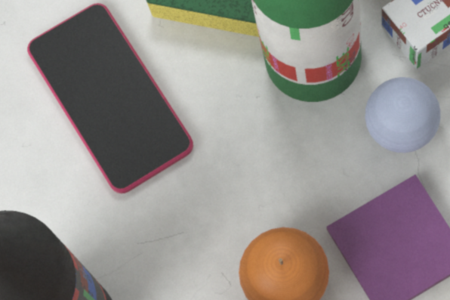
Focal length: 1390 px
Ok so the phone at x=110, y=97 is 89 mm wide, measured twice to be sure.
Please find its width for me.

89 mm

